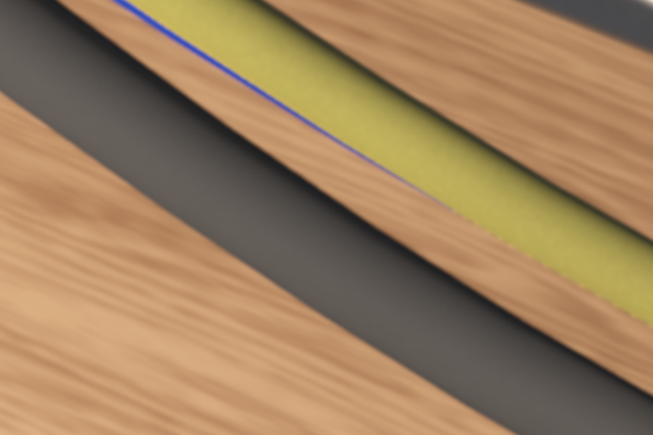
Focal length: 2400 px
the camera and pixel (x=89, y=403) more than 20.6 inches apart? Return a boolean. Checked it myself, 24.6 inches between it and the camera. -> true
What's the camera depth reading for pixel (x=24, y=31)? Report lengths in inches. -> ~13.4 inches
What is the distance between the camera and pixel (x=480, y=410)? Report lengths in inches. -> ~14.5 inches
